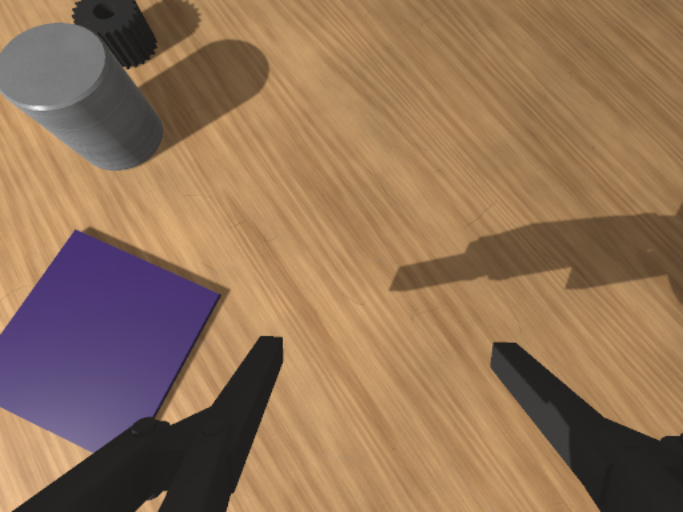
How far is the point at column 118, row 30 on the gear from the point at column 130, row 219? 11 cm
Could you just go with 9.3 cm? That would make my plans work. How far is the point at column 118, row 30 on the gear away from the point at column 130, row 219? 11 cm
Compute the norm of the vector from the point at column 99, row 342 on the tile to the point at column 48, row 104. 10.9 cm
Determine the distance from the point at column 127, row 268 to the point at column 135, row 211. 3.4 cm
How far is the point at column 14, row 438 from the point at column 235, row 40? 25.1 cm
